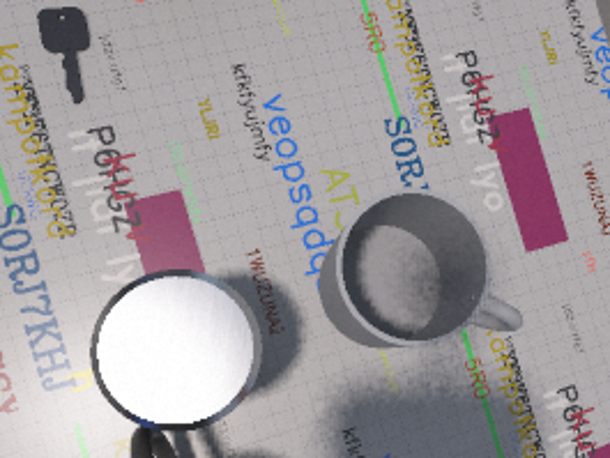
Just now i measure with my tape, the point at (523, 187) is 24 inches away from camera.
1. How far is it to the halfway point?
Going by the figure you gave, it's 12 inches.
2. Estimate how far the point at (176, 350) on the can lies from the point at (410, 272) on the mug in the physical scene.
Straight line: 9 inches.
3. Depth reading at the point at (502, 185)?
Depth: 24 inches.
